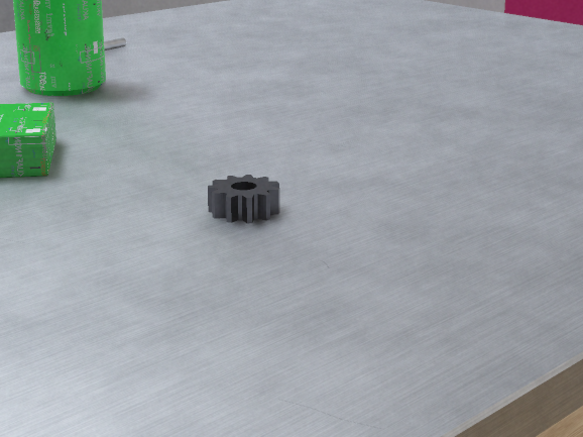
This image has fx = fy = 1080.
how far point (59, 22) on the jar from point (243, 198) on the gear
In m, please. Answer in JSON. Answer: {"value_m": 0.343}
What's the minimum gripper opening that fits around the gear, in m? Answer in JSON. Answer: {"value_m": 0.043}
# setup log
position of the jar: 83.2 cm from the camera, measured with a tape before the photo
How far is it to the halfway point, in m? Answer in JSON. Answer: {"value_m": 0.416}
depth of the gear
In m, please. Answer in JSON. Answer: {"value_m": 0.593}
